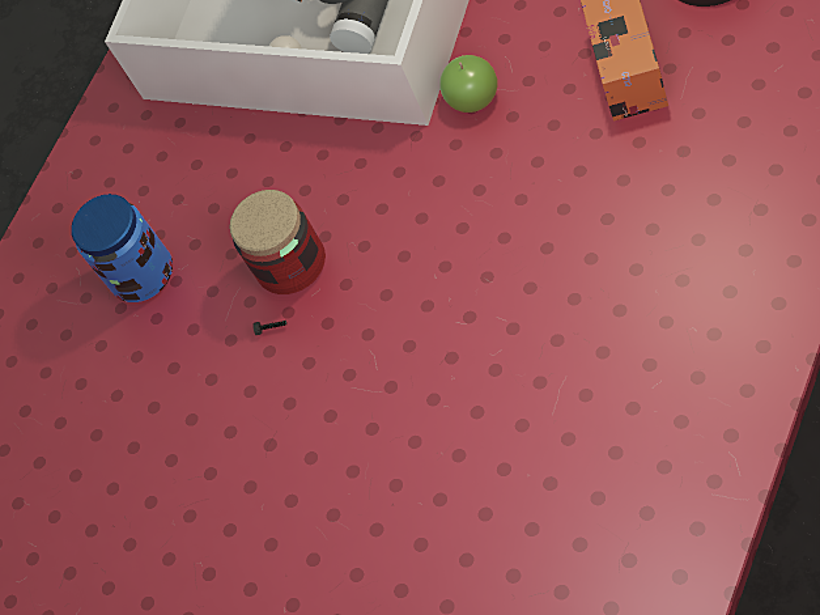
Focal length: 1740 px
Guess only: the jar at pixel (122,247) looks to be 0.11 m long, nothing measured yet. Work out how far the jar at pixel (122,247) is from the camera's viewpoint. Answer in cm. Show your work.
True size ≈ 13.4 cm
Endpoints: (86, 202), (155, 294)
Size in pixels = √((155 − 86)² + (294 − 202)²) = 115 px
Distance from the camera = focal length × true size / size in pixels = 1740 × 13.4 / 115 = 202.7 cm
